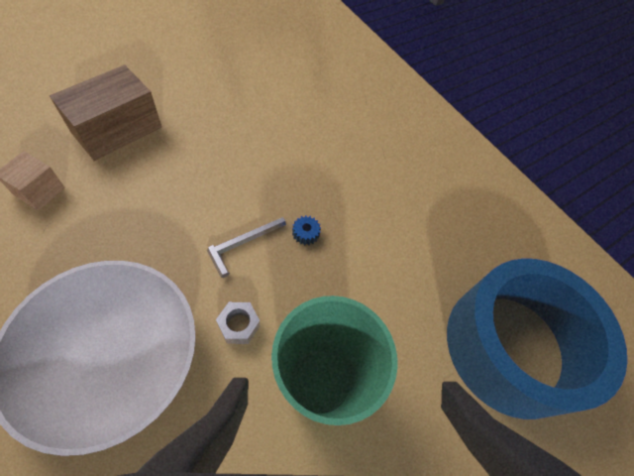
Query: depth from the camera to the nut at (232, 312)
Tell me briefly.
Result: Depth: 0.285m.
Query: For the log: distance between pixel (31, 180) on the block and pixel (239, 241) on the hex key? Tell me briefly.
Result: Somewhere around 0.158m.
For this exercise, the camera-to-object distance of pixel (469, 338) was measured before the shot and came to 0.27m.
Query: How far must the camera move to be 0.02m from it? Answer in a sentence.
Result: That comes to 0.25m.
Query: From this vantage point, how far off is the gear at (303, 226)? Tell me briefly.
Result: 0.334m from the camera.
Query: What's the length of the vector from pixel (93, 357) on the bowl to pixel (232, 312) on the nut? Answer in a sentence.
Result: I get 0.094m.
